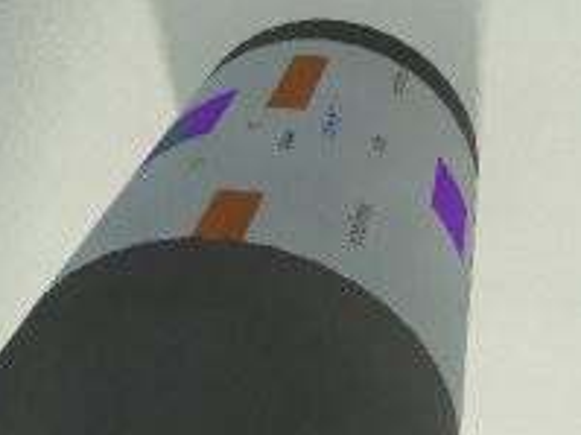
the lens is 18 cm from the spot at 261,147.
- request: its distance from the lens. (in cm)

18 centimeters

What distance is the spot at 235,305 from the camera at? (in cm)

about 13.6 centimeters

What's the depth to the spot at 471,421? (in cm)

about 29.1 centimeters

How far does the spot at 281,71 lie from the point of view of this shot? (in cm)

about 21.5 centimeters

